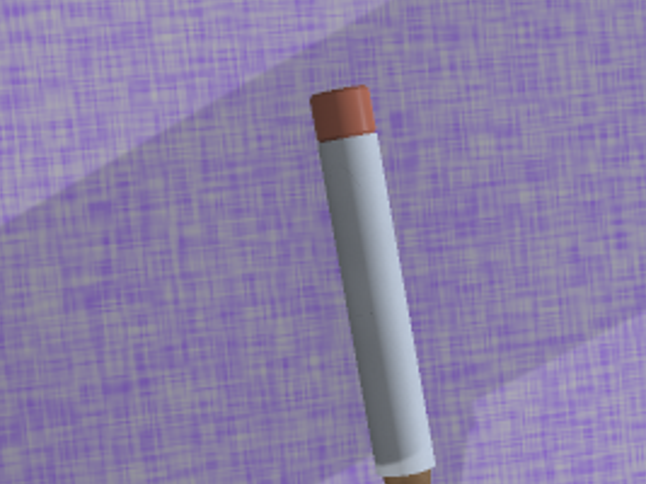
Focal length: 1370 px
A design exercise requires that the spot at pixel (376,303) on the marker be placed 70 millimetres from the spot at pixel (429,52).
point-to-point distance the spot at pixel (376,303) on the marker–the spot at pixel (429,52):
75 millimetres
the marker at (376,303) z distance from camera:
373 millimetres
